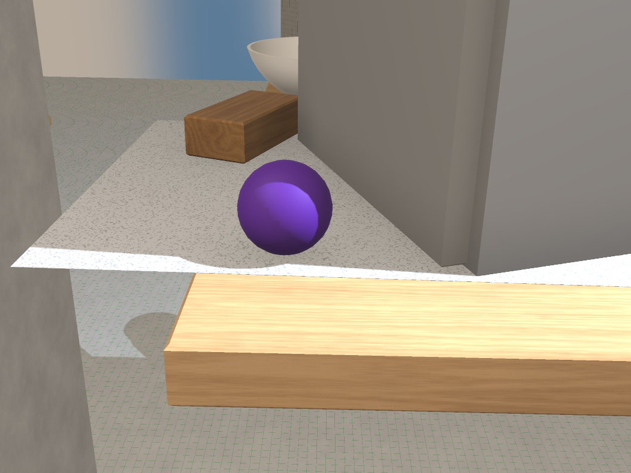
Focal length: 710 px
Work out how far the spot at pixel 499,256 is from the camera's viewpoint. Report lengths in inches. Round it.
about 13 inches
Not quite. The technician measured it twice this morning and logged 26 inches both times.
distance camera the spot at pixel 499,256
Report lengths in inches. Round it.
26 inches
